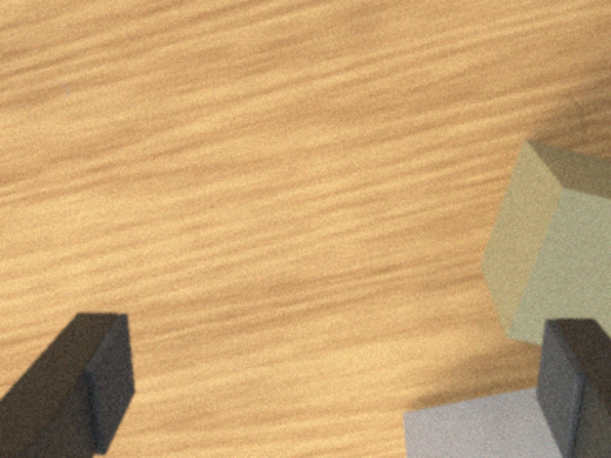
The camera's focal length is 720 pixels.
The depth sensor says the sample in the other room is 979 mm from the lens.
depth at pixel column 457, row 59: 149 mm
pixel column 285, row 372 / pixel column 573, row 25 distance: 105 mm
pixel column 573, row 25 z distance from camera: 145 mm
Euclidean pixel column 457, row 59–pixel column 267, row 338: 80 mm
